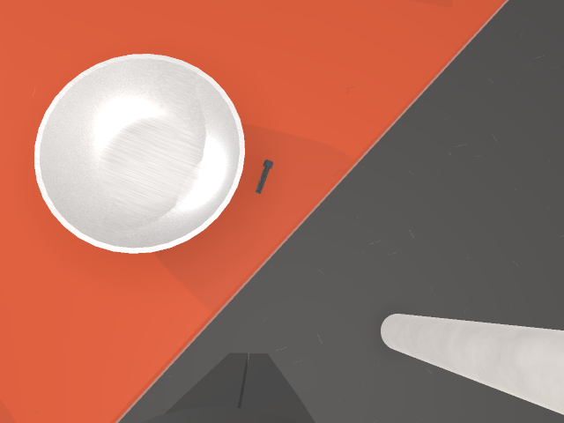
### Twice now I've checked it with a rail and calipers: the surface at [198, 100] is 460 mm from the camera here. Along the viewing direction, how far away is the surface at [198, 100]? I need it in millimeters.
460 mm

